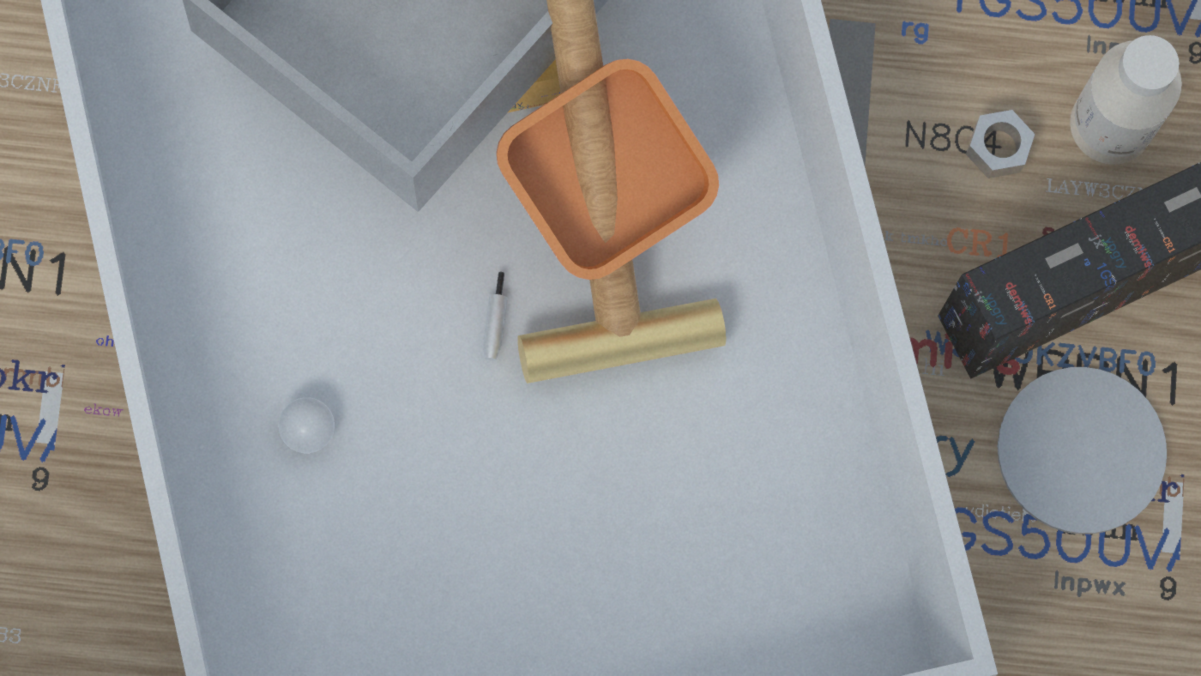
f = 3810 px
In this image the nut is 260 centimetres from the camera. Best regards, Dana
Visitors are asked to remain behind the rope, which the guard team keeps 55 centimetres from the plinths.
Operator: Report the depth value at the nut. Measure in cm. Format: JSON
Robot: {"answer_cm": 260}
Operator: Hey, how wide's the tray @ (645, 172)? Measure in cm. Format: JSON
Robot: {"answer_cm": 12}
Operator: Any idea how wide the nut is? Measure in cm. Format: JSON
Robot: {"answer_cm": 4}
